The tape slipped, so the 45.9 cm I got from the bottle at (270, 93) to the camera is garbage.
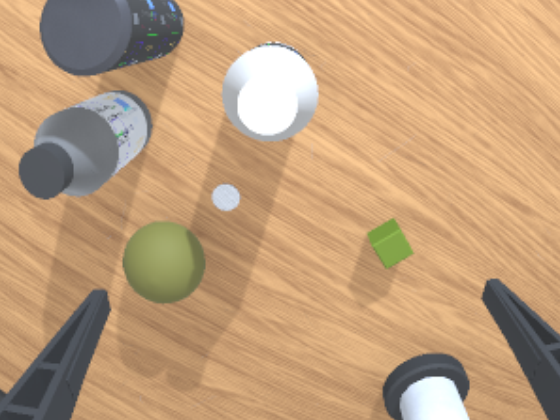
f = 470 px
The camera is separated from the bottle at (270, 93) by 22.6 cm.
